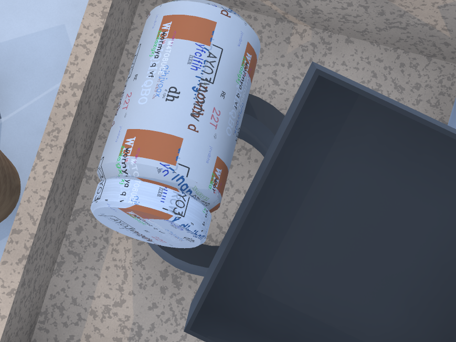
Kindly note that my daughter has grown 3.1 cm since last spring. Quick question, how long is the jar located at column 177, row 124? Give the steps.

Depth ≈ 35.3 cm
Edges: (144, 241), (206, 0)
Size in pixels = √((206 - 144)² + (241 - 0)²) = 249 px
Focal length ≈ 730 px
Physical size = depth · size in pixels / focal length = 35.3 · 249 / 730 = 12.0 cm
